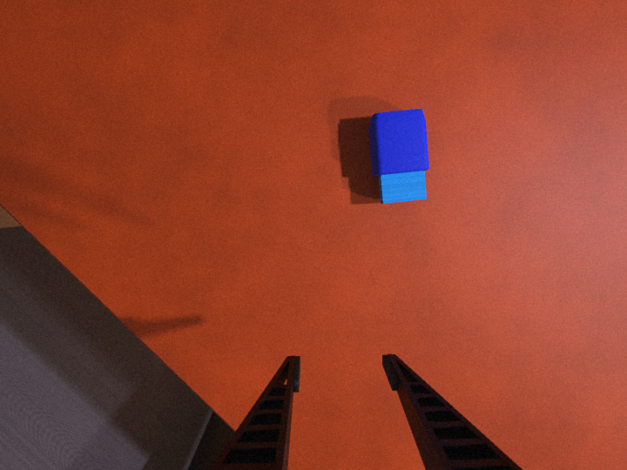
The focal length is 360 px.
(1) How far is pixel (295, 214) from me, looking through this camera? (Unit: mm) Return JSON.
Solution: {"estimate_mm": 205}
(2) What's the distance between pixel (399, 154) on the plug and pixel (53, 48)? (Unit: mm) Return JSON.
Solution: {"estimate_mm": 195}
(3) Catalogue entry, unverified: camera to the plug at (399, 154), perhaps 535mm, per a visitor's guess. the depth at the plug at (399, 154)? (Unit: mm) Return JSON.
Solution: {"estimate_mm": 186}
